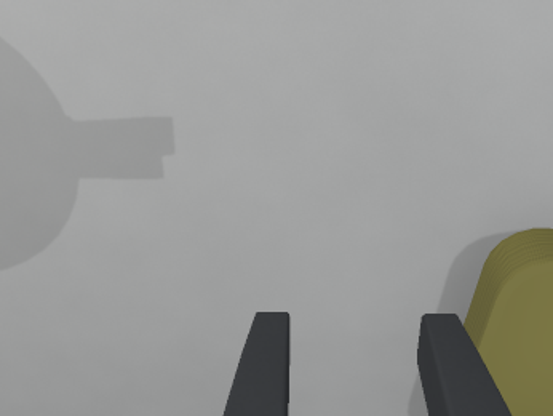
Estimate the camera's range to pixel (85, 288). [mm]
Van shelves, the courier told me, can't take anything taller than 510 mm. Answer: 250 mm
